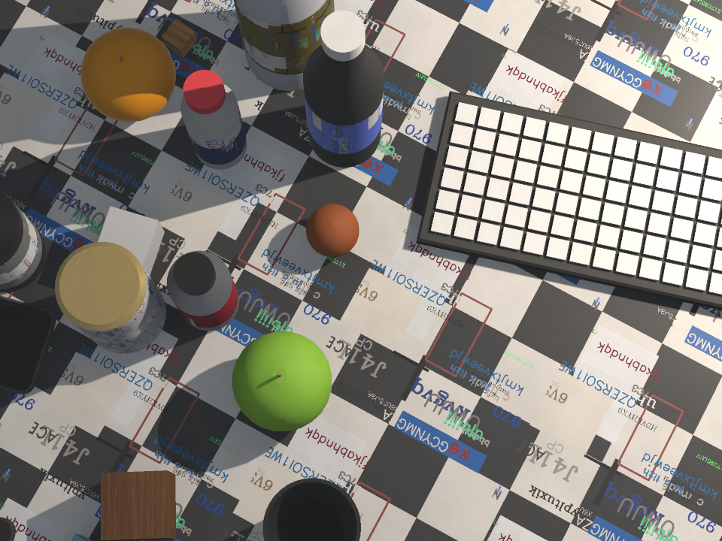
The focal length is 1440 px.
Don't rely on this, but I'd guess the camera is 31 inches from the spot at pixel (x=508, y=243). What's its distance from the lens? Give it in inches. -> I'd estimate 45.5 inches.
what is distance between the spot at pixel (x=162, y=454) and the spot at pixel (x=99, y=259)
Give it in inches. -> Around 7.2 inches, point to point.
